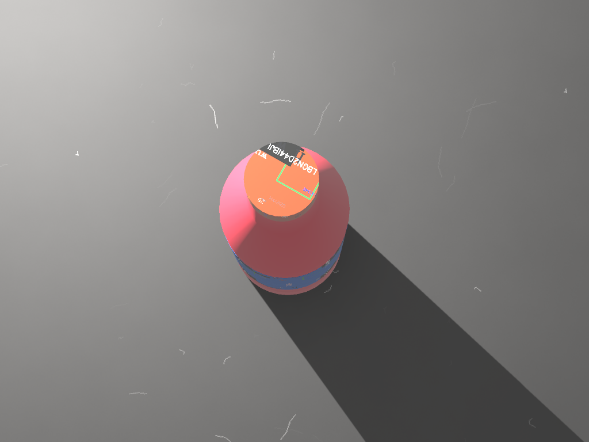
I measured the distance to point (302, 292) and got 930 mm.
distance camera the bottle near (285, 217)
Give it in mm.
677 mm

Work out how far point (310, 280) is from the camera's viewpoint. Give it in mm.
857 mm

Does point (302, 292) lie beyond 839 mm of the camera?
yes

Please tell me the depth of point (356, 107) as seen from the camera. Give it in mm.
946 mm

